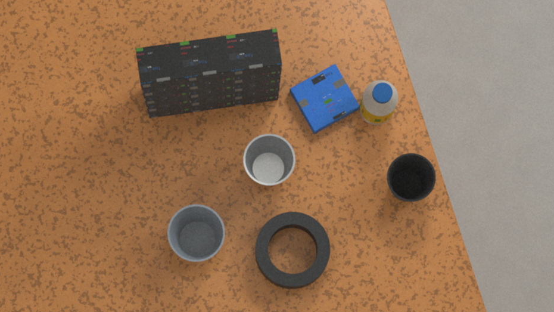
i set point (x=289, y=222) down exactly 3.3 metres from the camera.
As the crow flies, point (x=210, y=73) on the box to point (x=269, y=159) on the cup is 0.3 metres.
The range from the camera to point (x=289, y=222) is 3.3 metres.
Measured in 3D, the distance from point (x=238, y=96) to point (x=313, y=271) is 0.3 metres.
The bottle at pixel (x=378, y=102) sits 3.2 metres from the camera.
